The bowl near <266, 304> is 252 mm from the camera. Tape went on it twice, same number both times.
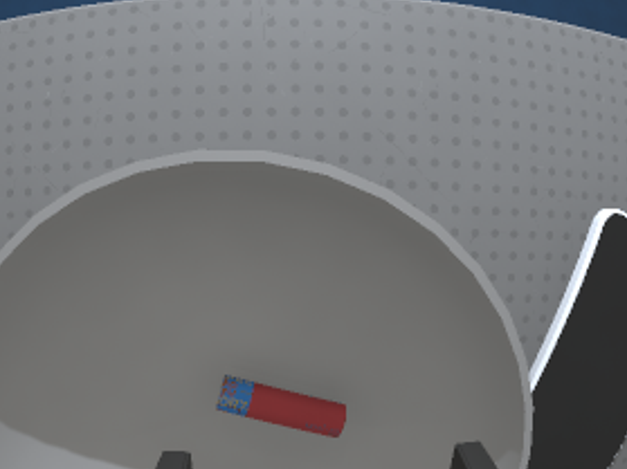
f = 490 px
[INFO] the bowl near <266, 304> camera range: 252 mm
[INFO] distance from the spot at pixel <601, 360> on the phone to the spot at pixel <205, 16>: 308 mm
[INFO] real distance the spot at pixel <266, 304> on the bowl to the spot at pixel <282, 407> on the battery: 54 mm
